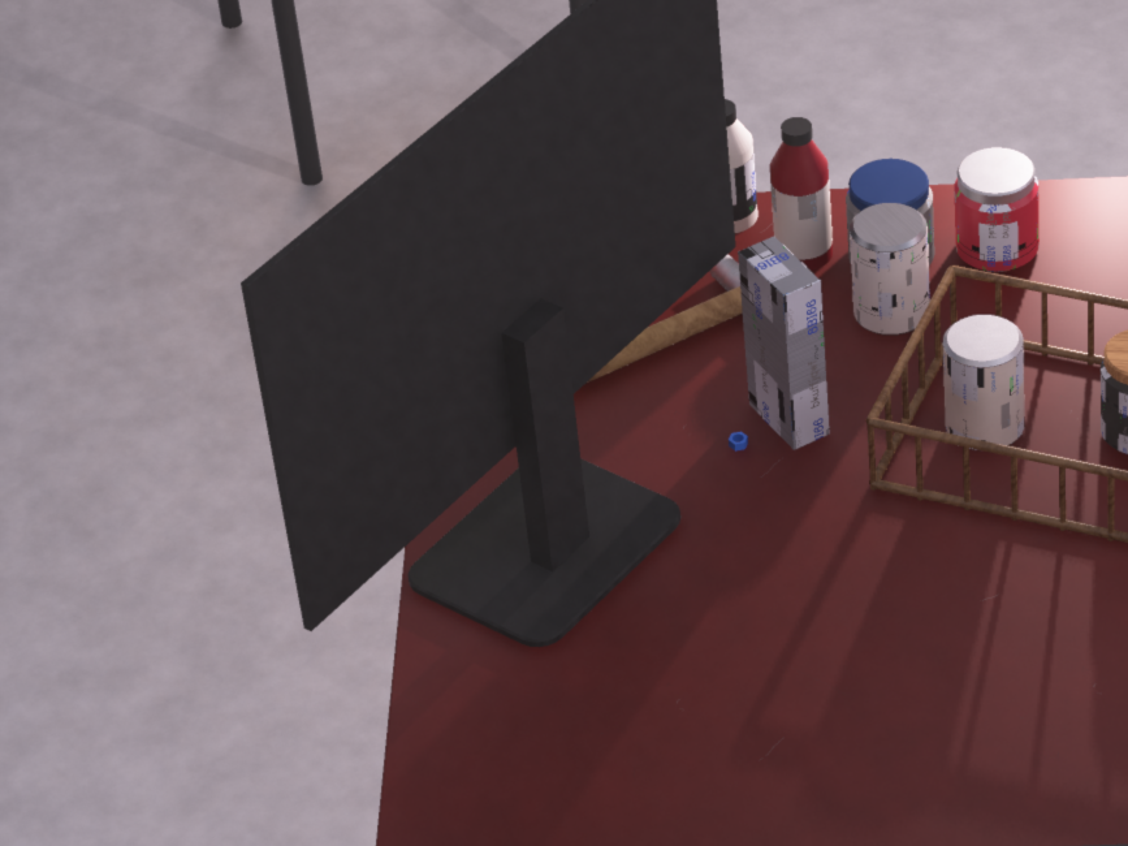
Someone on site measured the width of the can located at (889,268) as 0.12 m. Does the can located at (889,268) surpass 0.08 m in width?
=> yes
